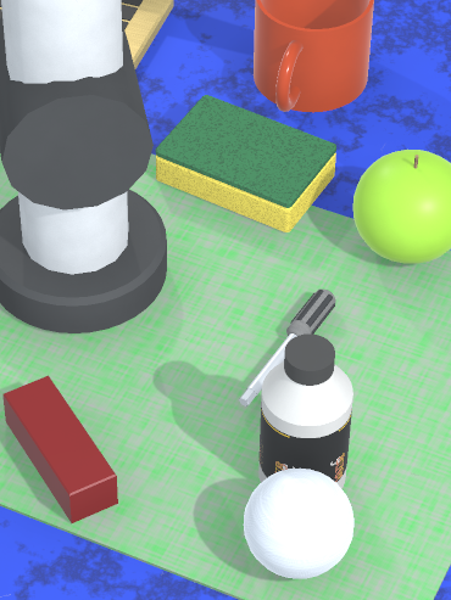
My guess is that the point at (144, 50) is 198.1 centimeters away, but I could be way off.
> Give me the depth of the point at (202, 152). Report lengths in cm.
142.7 centimeters
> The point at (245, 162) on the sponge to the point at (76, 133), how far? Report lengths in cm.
22.1 centimeters
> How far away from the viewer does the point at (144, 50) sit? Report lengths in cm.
154.4 centimeters
